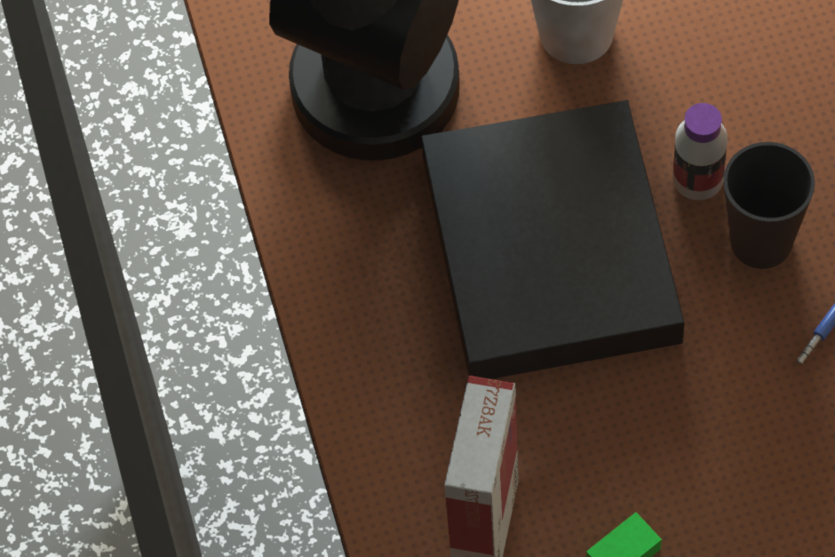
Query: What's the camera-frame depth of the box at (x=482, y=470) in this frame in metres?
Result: 2.03 metres.
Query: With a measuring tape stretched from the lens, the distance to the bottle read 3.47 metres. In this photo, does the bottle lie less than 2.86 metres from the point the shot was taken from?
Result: No.
